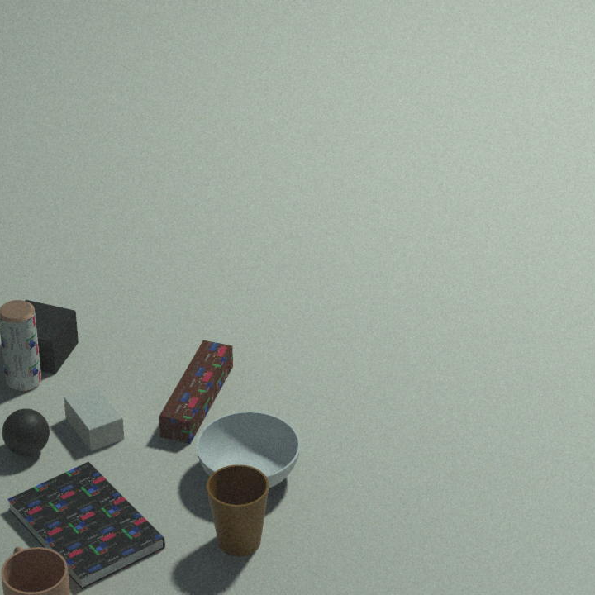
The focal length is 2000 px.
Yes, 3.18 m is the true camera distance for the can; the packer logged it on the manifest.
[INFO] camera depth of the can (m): 3.18
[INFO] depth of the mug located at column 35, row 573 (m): 2.82
